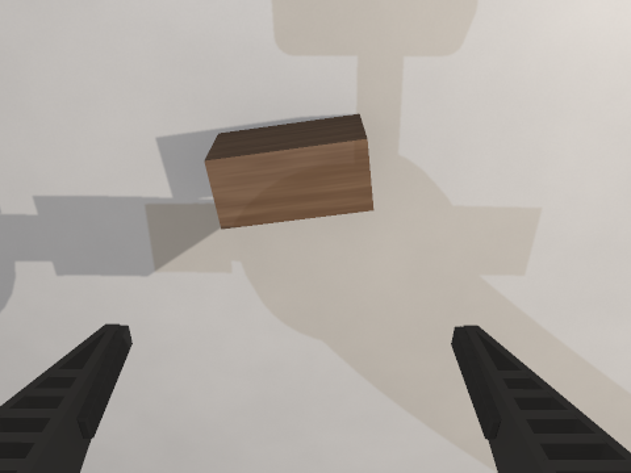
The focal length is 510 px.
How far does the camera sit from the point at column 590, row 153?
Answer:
20.2 cm
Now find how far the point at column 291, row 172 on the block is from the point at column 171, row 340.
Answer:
11.9 cm
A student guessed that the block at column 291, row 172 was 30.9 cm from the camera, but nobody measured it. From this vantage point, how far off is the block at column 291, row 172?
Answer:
17.2 cm
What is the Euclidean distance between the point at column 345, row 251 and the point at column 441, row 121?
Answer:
6.7 cm
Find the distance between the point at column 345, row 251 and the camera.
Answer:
22.3 cm
